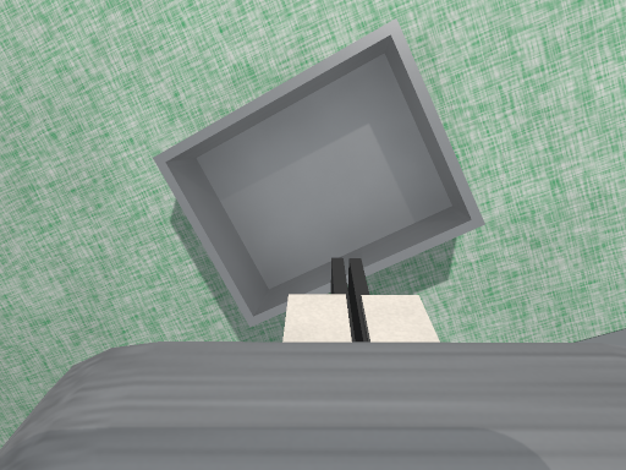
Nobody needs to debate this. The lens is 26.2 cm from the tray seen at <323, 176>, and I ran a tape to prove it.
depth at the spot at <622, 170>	24.4 cm.
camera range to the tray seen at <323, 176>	26.2 cm.
